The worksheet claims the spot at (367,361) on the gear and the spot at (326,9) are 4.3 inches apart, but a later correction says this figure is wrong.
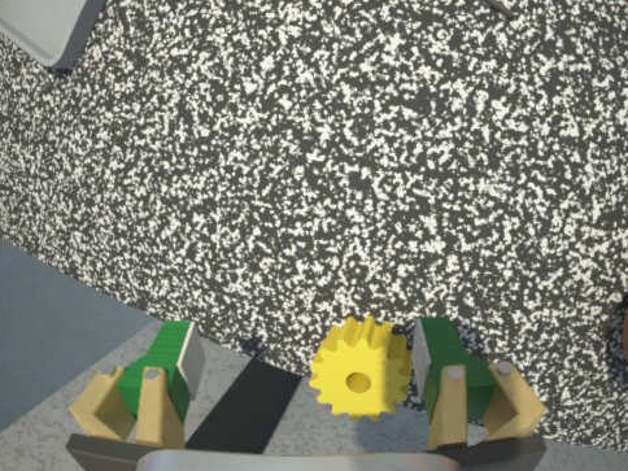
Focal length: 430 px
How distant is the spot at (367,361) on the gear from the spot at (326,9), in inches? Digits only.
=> 5.9
